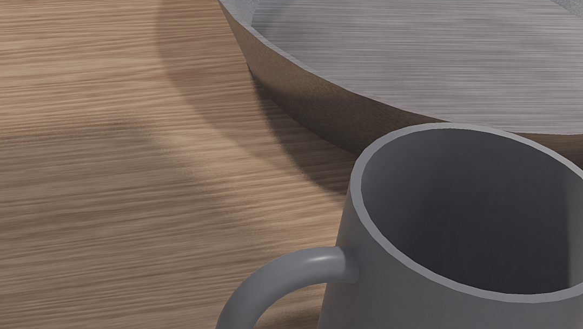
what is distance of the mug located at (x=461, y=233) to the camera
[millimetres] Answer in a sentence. It's about 357 mm away.
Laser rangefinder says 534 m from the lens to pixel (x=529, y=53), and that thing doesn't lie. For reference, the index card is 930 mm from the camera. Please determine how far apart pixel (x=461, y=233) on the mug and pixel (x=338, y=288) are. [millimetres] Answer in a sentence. I get 63 mm.
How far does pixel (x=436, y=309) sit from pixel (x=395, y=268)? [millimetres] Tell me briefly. Estimated: 15 mm.
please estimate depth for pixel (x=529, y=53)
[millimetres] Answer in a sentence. It looks closer to 534 mm, so I'd double-check that 534 m.
